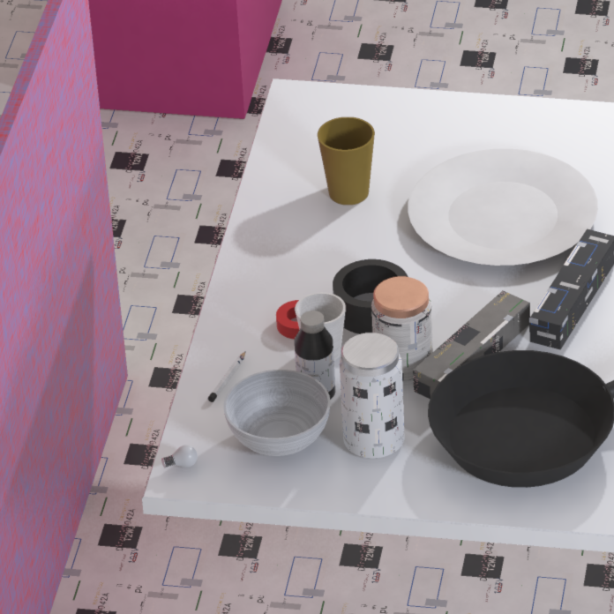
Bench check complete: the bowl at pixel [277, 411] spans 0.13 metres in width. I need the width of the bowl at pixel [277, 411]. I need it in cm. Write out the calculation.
Real size = 13.0 cm (your figure)
So the width is 13.0 cm.
